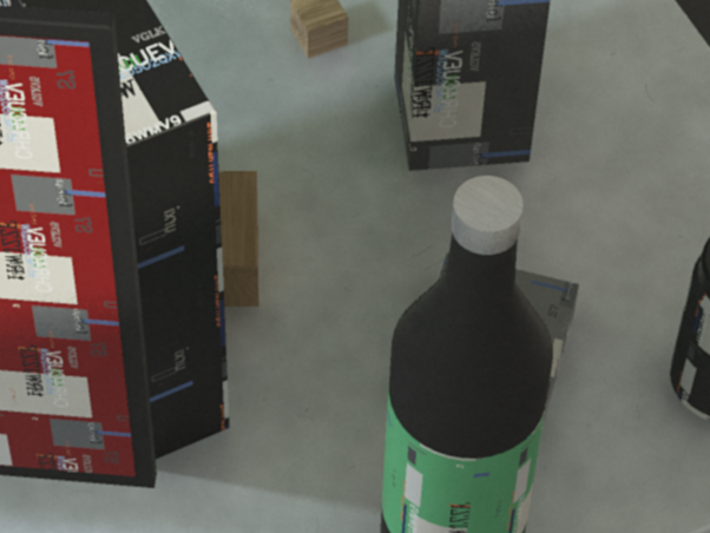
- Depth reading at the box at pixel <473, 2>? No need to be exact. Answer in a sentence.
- It's roughly 51 in from the lens.
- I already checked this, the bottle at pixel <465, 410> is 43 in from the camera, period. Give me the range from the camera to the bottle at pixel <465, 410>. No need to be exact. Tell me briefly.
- Based on your figure, 43 in.
